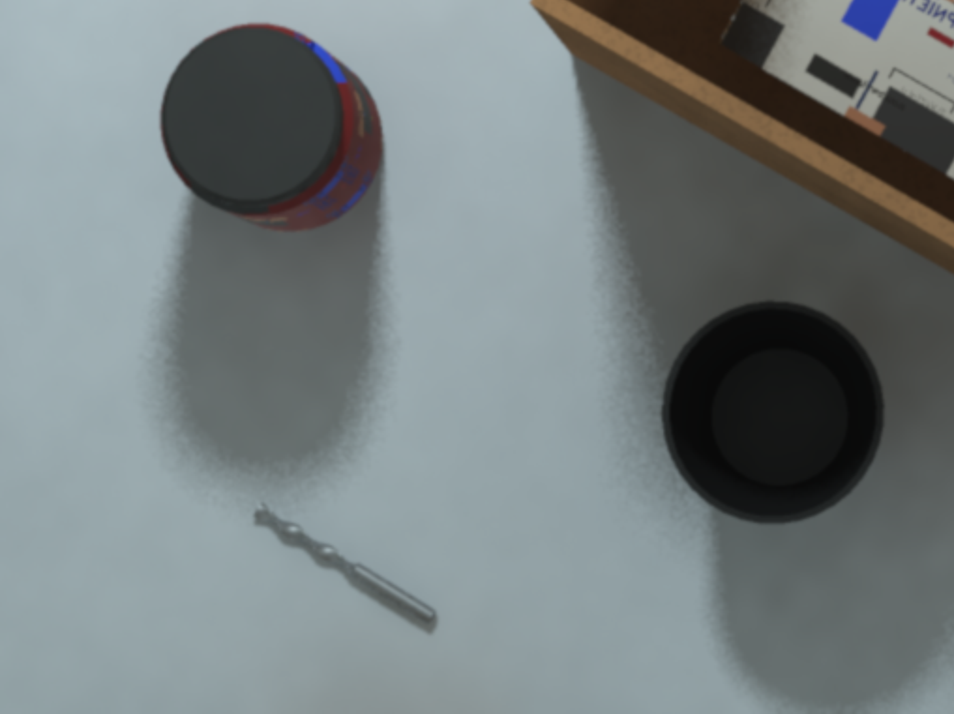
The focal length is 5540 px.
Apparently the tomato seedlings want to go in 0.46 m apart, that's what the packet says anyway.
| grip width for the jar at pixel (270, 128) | 0.08 m |
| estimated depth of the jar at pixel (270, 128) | 2.19 m |
